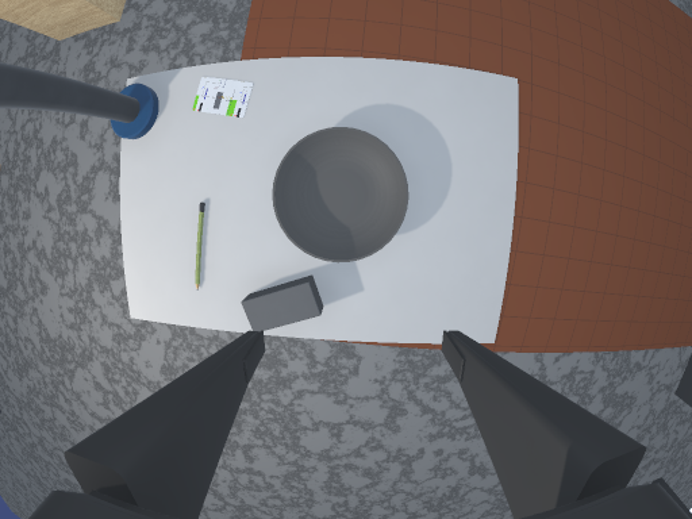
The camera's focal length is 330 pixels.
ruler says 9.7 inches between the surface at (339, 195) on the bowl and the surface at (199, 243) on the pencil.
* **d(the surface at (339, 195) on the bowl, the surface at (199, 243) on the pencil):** 9.7 inches.
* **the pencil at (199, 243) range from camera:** 20.5 inches.
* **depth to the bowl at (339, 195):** 19.8 inches.
